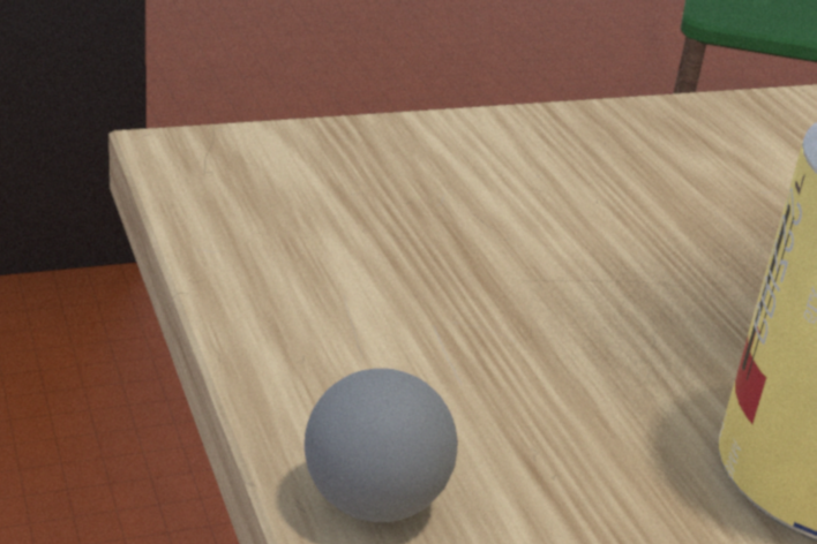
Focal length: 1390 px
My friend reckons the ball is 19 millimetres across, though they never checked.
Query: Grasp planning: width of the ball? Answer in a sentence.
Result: The ball has a width of 41 millimetres.
